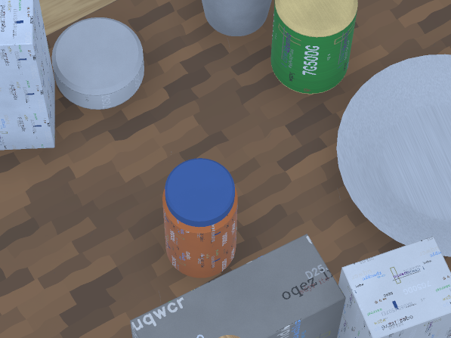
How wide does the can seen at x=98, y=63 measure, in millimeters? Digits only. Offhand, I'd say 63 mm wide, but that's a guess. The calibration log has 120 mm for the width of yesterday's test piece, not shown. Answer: 84
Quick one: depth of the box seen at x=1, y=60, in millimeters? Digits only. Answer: 1165
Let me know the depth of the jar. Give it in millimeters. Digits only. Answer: 1140
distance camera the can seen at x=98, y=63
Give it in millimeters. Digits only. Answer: 1310
